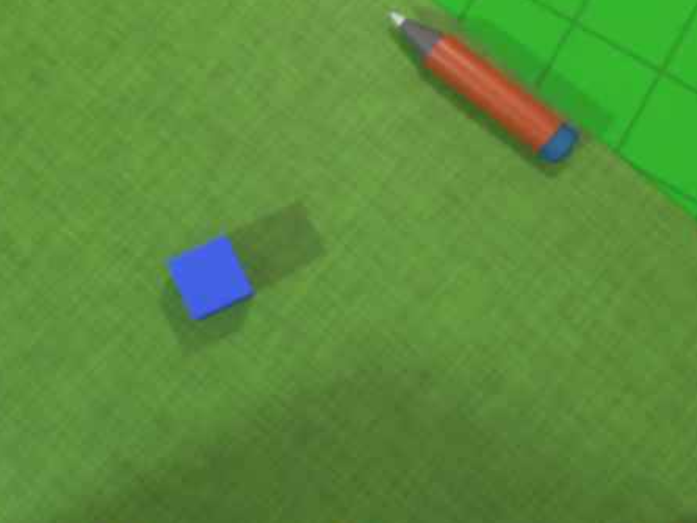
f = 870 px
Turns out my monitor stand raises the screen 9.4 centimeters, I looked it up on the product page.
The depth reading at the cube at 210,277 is 33.4 centimeters.
